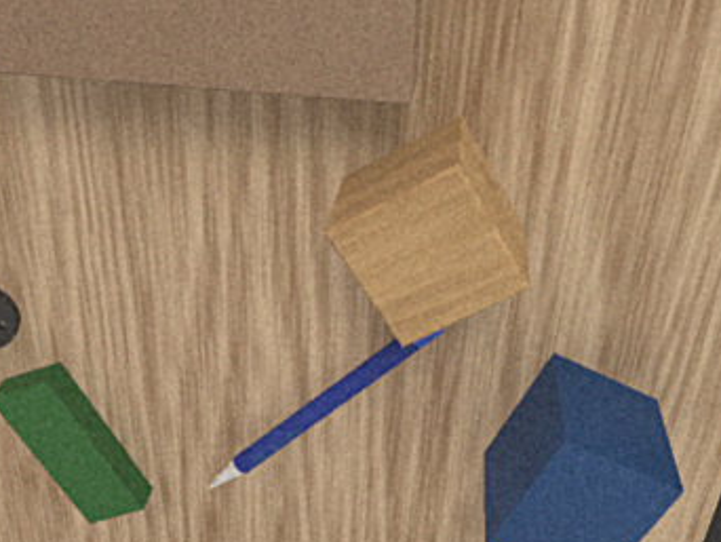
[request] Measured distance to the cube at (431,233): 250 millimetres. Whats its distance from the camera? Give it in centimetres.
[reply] 25 cm
